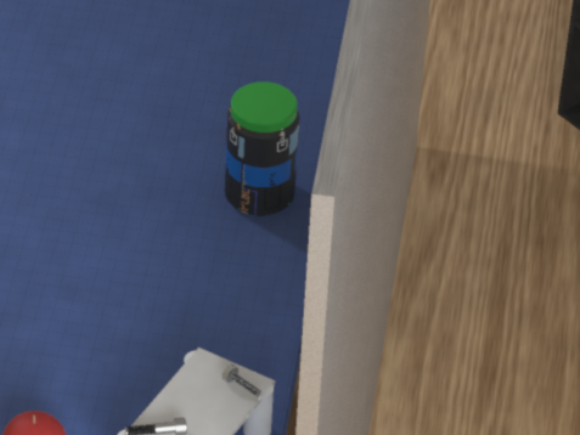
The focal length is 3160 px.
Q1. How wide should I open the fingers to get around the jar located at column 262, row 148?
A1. 0.08m

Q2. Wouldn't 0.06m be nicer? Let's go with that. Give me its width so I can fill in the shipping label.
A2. 0.08m

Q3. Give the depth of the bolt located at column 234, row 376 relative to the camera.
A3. 3.35m

